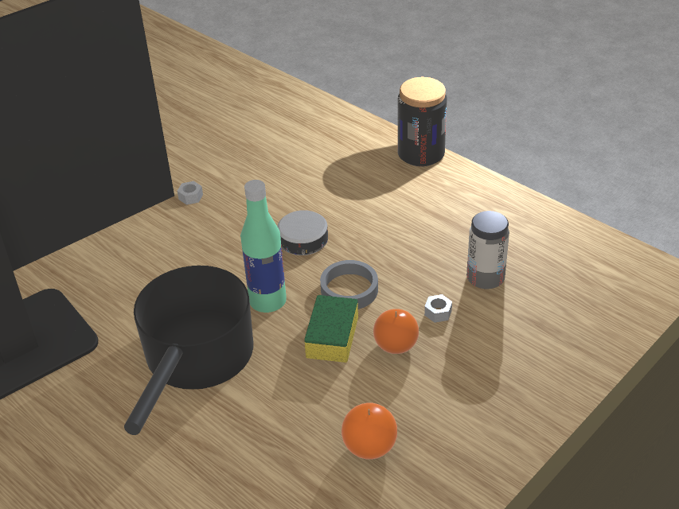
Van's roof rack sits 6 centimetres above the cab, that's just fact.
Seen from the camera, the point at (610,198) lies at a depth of 276 centimetres.
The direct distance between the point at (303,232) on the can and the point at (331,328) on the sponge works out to 24 centimetres.
